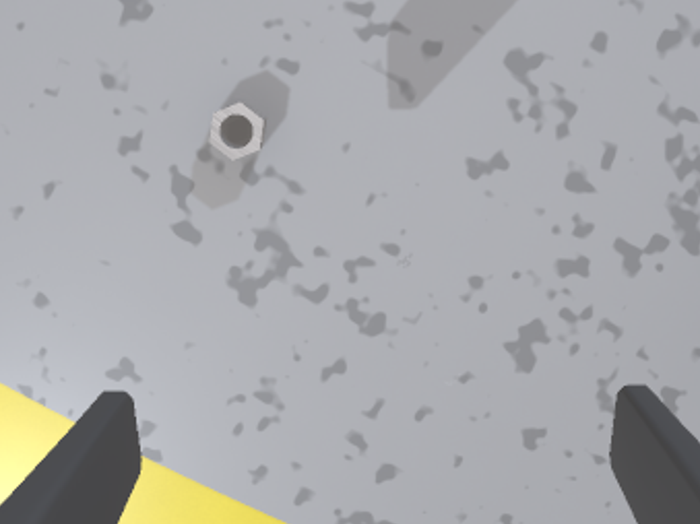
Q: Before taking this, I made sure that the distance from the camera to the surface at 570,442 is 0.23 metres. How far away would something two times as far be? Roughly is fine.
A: 0.46 metres
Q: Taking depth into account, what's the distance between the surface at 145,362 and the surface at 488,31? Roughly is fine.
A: 0.13 metres
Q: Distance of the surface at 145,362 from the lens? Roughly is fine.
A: 0.23 metres
